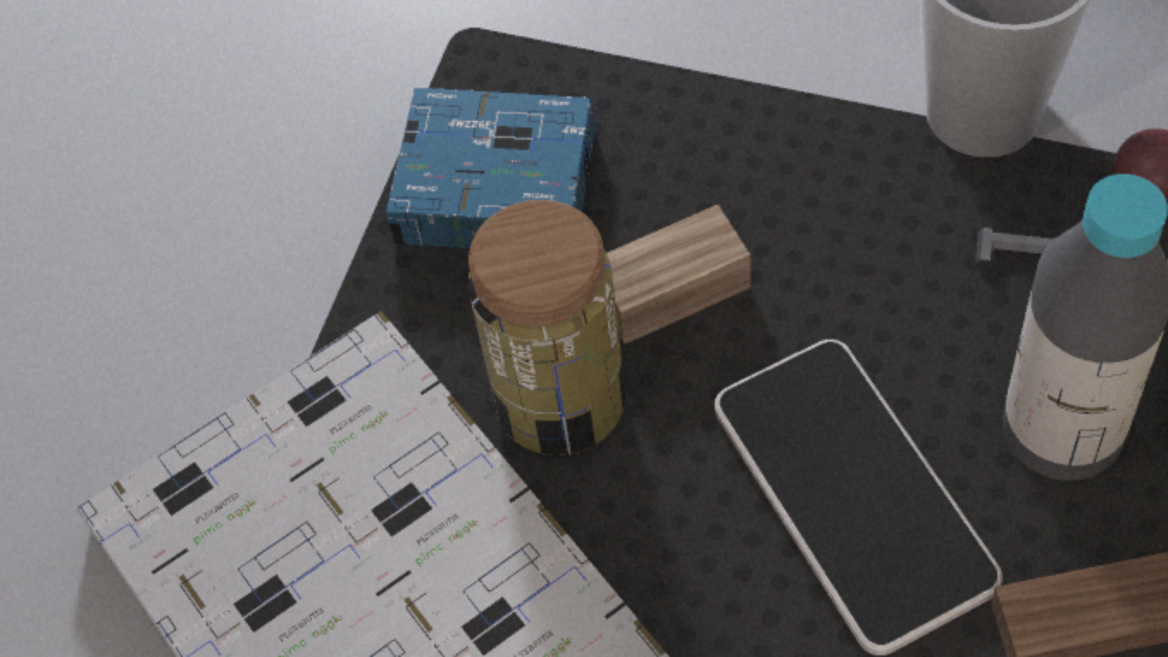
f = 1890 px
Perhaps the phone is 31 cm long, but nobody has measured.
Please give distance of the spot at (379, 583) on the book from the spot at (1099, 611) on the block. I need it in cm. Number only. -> 30.5
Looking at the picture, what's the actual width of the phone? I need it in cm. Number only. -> 7
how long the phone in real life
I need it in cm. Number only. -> 14.4
